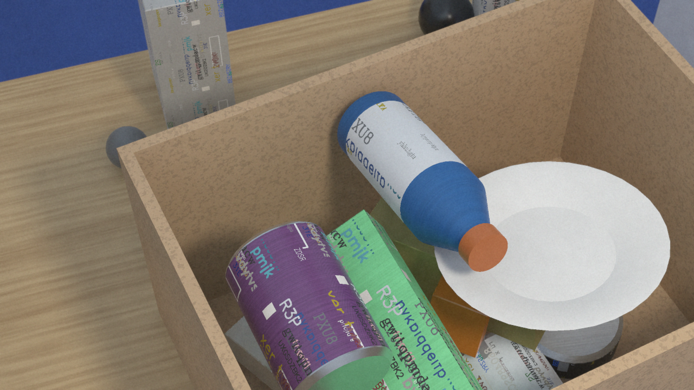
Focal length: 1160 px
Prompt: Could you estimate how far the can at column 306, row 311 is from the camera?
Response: 0.73 metres.

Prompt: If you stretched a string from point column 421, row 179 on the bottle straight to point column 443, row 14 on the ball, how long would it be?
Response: 0.378 metres.

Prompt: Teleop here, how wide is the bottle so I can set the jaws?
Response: 0.057 metres.

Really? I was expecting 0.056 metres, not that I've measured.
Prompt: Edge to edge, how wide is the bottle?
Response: 0.057 metres.

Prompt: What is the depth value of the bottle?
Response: 0.783 metres.

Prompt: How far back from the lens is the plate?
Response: 0.816 metres.

